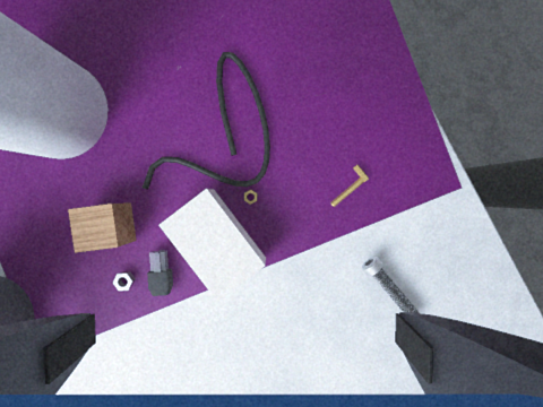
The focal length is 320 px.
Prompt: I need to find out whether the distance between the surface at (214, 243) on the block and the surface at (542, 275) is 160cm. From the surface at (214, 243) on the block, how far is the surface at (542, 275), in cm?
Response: 129cm

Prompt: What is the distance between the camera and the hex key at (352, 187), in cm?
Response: 24.6cm

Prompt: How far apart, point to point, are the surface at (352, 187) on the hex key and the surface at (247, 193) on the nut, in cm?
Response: 8.2cm

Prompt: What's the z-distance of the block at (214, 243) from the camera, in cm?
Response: 22.1cm

